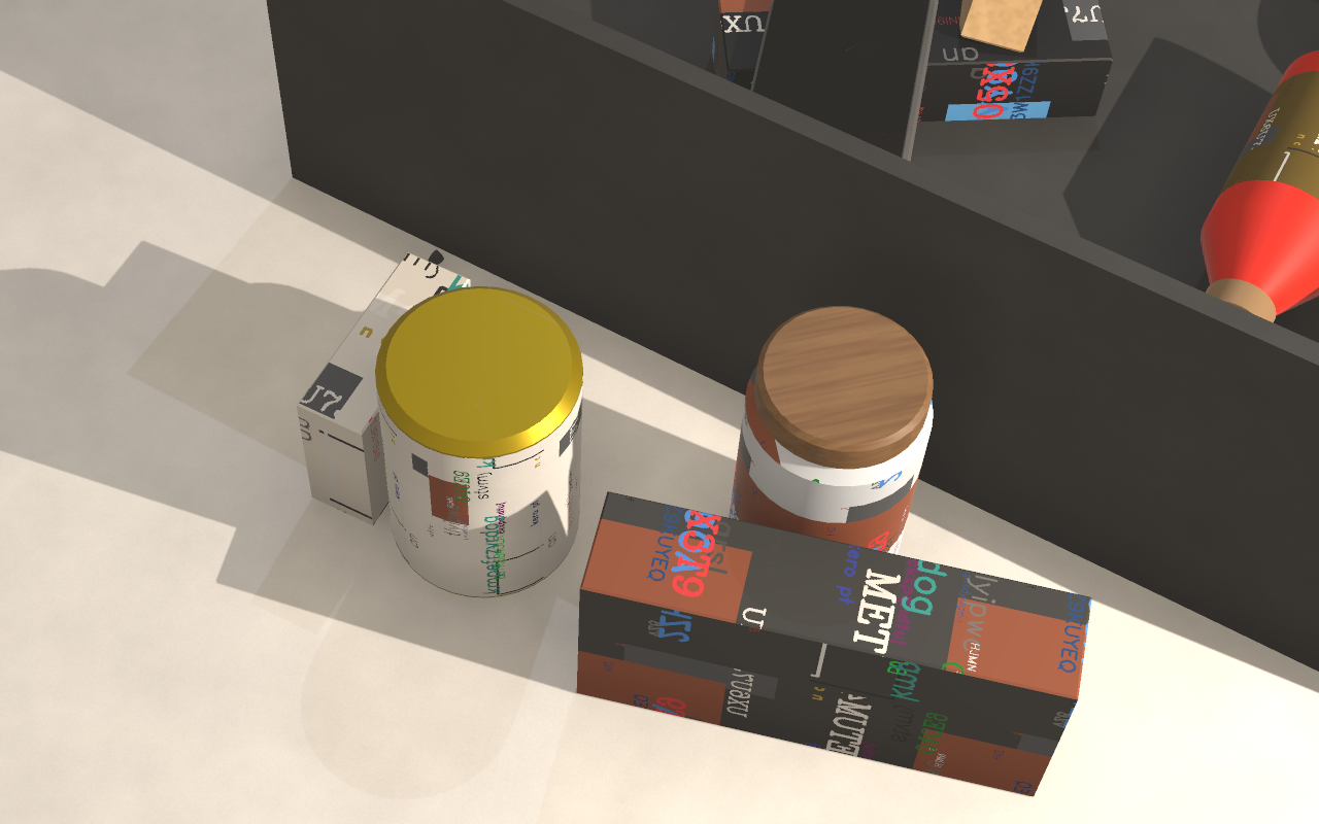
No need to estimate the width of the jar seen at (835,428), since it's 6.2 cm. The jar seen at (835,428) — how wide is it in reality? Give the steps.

Physical size = 6.2 cm (your figure)
There's nothing to calculate: the width is 6.2 cm.
